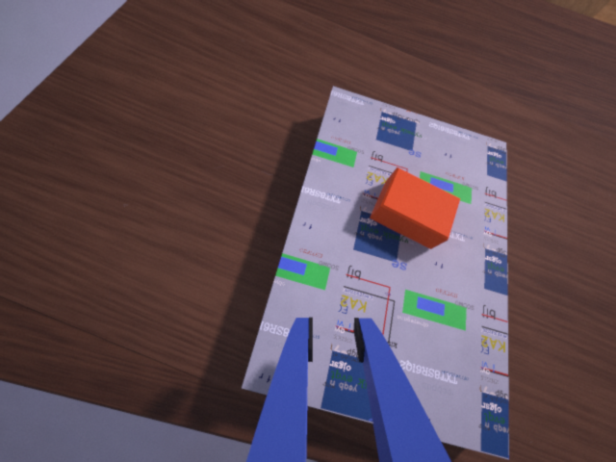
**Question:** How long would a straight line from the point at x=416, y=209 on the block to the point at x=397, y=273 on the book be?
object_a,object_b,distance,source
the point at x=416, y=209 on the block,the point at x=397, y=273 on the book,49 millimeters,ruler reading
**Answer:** 49 millimeters

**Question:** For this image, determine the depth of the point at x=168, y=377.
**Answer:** 204 millimeters

